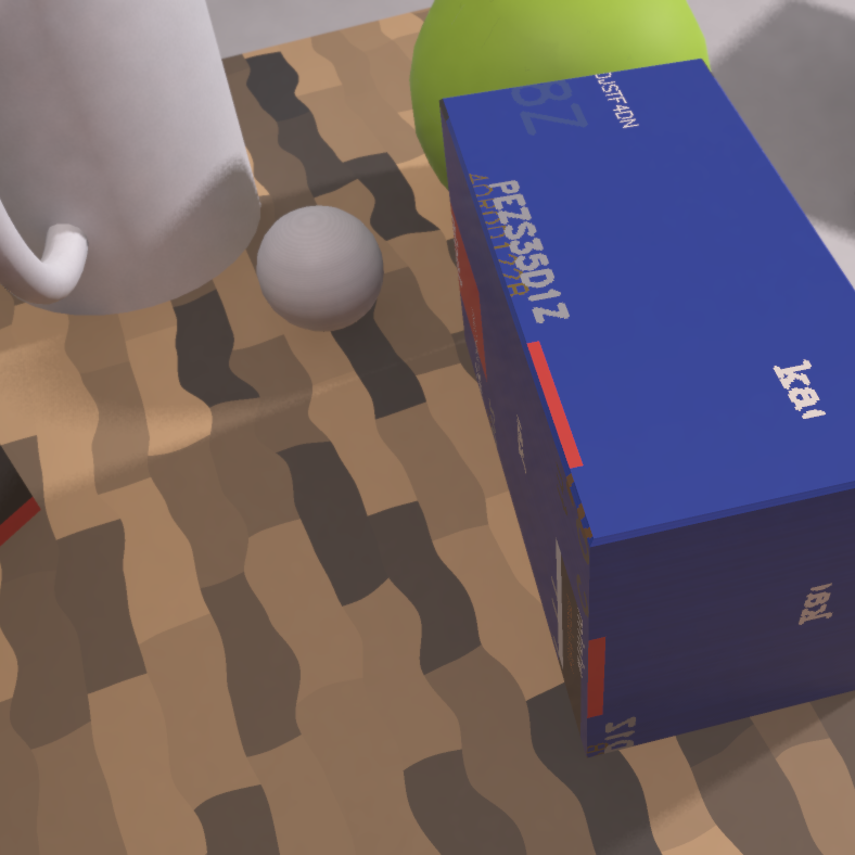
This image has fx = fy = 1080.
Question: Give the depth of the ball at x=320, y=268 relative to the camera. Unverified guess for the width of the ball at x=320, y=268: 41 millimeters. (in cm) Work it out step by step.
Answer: Physical size: about 3.1 cm
Edge pixels: (257, 269), (383, 269)
Size in the image = 383 - 257 = 126 px
Distance from the camera = focal length * physical size / size in the image = 1080 * 3.1 / 126 = 26.6 cm
